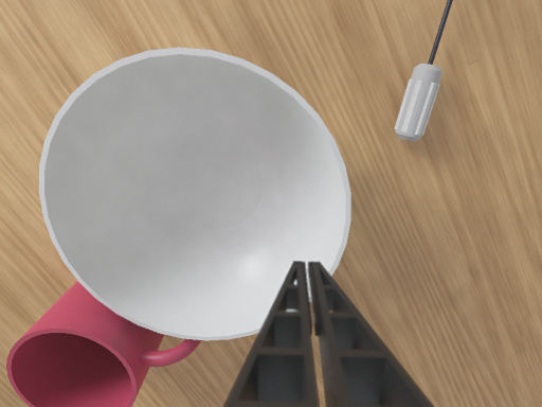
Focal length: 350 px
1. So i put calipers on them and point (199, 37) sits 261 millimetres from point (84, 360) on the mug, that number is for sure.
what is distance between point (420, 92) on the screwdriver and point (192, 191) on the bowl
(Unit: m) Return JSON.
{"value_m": 0.171}
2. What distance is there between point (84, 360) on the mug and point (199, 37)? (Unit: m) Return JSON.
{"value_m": 0.261}
